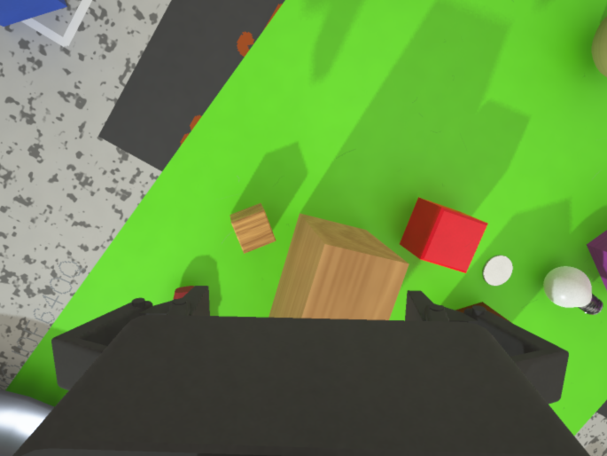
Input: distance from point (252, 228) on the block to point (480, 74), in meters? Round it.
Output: 0.15 m
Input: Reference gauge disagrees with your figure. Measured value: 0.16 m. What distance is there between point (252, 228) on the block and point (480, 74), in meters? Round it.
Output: 0.16 m
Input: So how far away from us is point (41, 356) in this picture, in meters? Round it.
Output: 0.24 m
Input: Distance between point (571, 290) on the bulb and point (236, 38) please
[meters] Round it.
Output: 0.25 m
